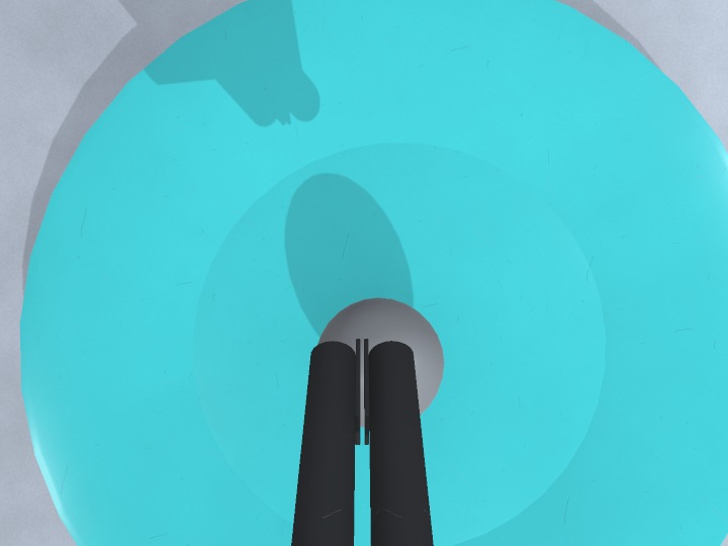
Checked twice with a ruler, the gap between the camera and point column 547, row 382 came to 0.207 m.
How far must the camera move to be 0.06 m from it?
0.147 m
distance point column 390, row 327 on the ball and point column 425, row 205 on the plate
0.061 m
